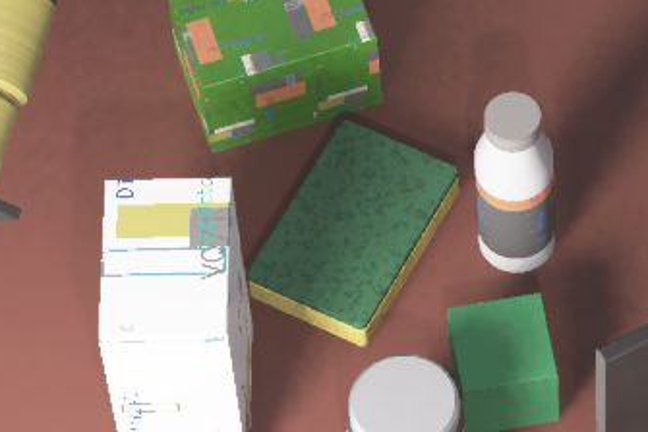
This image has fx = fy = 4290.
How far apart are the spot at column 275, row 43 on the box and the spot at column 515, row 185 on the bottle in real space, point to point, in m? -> 0.17 m
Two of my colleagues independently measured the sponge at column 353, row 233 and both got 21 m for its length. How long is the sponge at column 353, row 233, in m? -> I think there's been a mix-up: it looks like 0.12 m, not 21 m.
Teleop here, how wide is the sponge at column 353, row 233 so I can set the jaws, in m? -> 0.08 m
